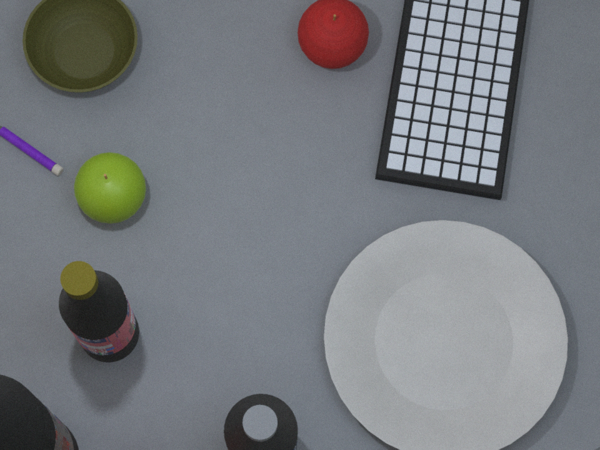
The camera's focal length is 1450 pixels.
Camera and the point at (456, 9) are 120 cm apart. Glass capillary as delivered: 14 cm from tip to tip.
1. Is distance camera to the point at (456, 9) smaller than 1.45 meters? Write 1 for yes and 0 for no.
1
